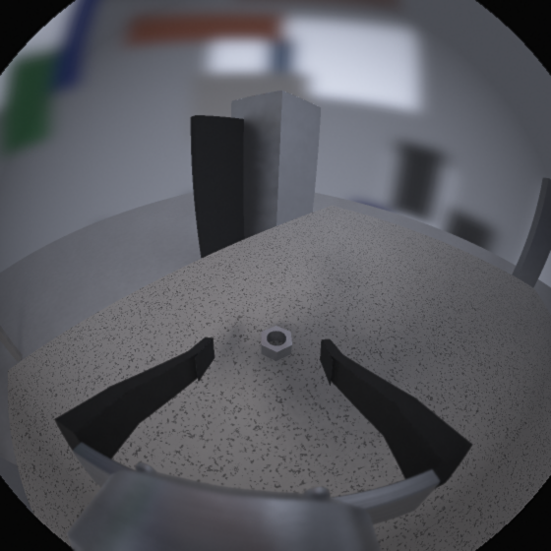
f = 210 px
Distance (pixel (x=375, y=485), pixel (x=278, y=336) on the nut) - 0.148 meters
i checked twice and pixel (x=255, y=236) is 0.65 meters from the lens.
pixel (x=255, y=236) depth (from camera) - 0.65 meters
